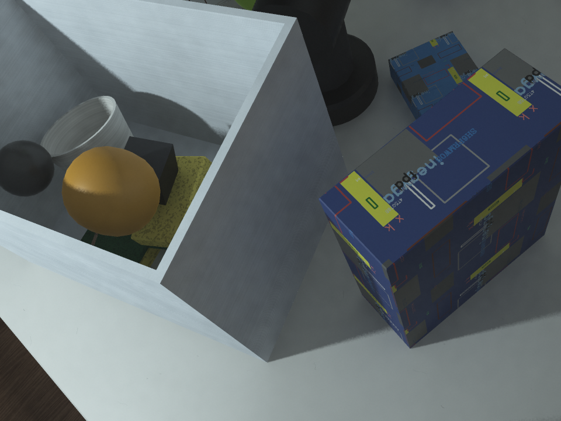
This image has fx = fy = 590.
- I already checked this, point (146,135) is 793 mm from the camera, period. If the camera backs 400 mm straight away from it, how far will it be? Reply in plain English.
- Going by the figure you gave, it's 1193 mm.
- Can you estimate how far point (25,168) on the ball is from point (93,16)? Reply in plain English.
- I get 168 mm.
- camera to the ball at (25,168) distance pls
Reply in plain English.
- It's 590 mm away.
